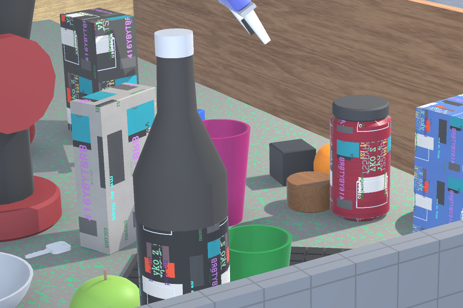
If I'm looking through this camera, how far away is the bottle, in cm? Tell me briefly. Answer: The camera is 86.8 centimetres from the bottle.
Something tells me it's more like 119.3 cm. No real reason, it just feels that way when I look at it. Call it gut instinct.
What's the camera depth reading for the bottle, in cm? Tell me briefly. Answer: Somewhere near 86.8 centimetres.
